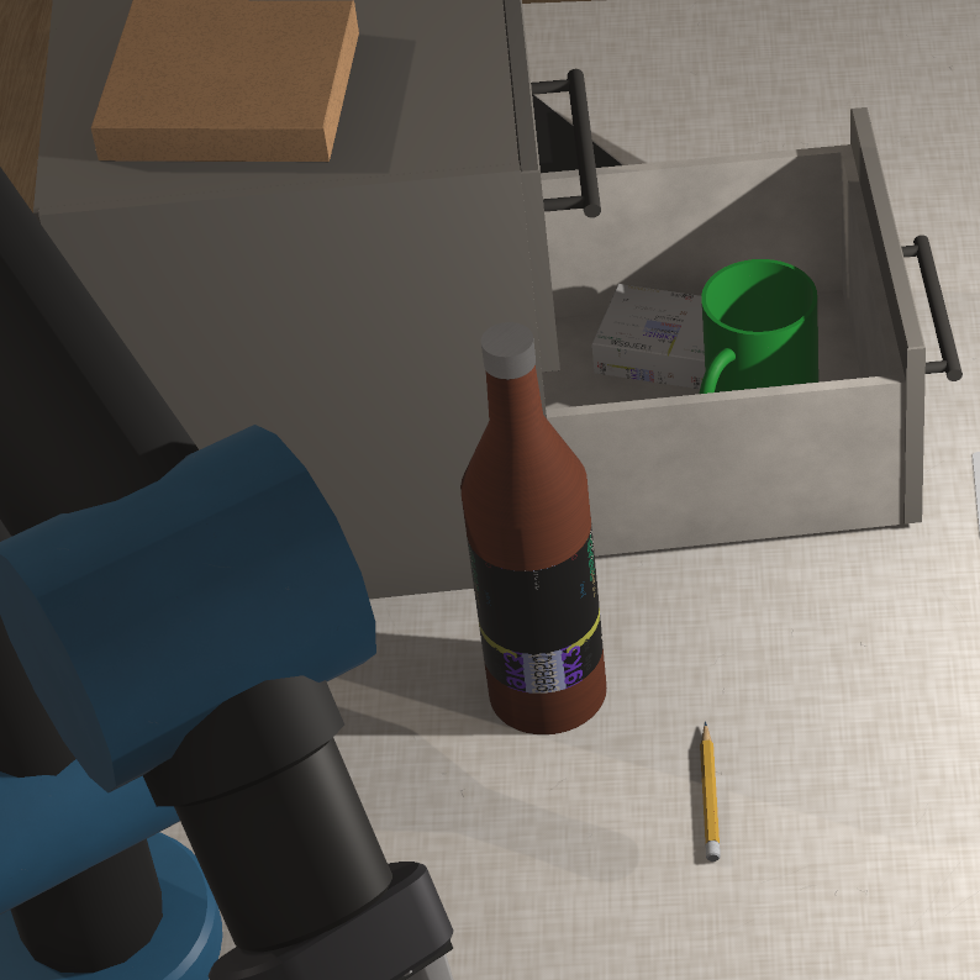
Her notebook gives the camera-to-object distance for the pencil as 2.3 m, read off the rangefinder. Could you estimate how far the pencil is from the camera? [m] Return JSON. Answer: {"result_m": 2.3}
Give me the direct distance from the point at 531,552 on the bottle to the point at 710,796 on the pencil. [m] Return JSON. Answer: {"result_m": 0.25}
